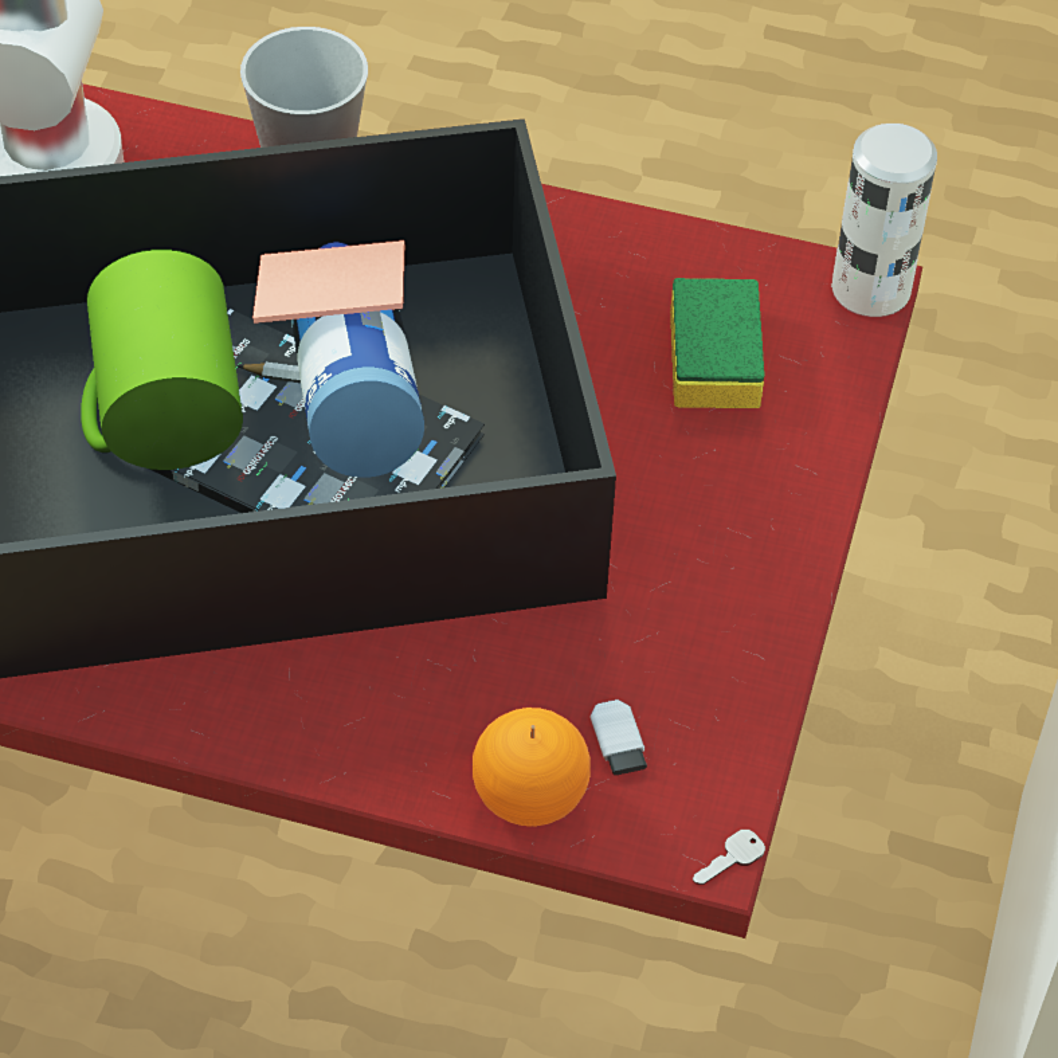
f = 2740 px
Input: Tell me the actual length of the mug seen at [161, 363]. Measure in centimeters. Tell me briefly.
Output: Looks like 14 centimeters.
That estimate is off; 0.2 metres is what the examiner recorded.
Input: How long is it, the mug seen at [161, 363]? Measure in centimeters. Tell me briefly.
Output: You said it's 20 centimeters.
